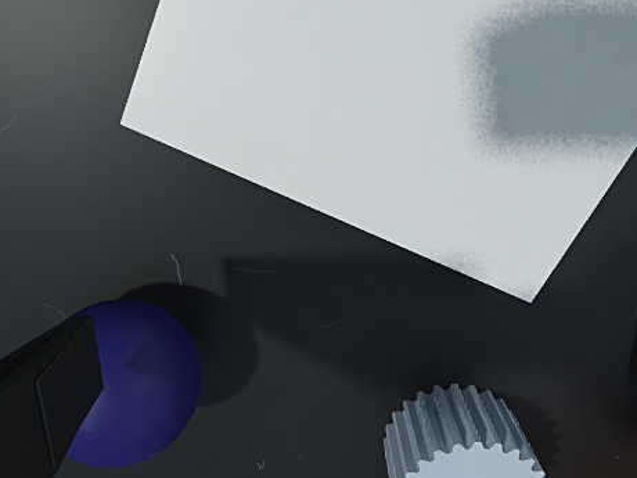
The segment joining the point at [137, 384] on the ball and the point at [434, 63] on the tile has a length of 3.7 inches.
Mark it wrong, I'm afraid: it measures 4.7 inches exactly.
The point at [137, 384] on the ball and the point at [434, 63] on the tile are 4.7 inches apart.
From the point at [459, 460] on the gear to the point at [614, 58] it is 5 inches.
